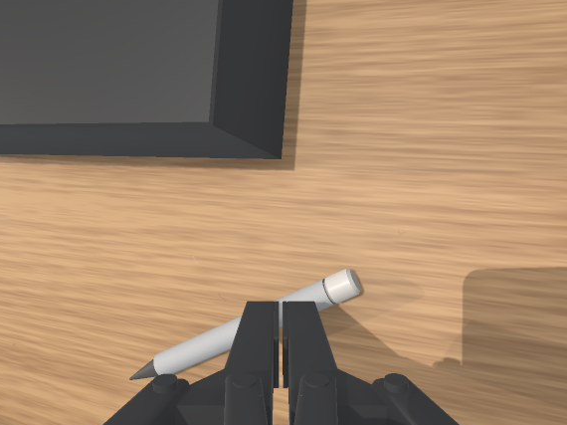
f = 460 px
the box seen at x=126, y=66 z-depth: 12.5 cm
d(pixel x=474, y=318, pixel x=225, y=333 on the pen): 8 cm
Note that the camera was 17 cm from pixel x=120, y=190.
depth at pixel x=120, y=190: 17 cm
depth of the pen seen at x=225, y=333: 14.3 cm
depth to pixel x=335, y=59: 14.5 cm
